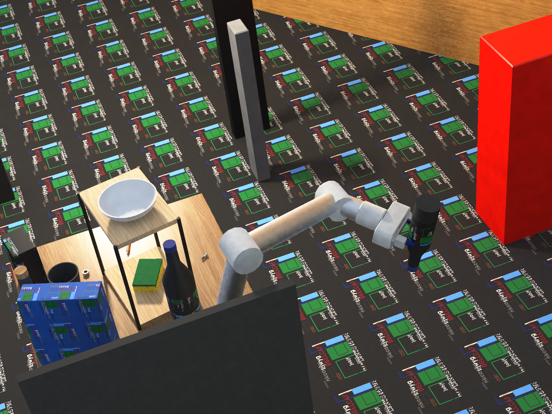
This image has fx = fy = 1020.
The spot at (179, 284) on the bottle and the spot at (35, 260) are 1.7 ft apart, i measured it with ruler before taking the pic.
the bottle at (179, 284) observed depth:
9.2 ft
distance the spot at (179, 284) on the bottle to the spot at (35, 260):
1.7 ft
